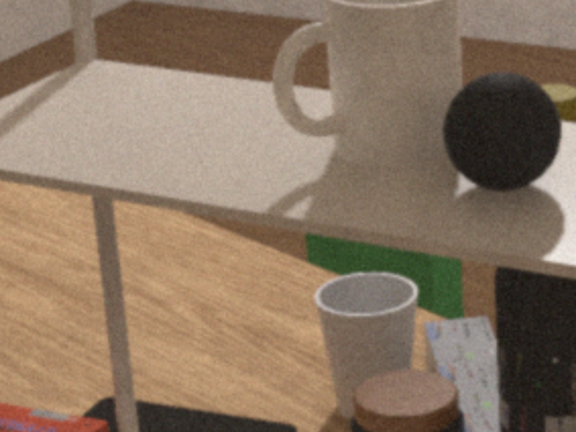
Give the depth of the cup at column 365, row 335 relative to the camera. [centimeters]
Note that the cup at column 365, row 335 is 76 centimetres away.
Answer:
76 cm
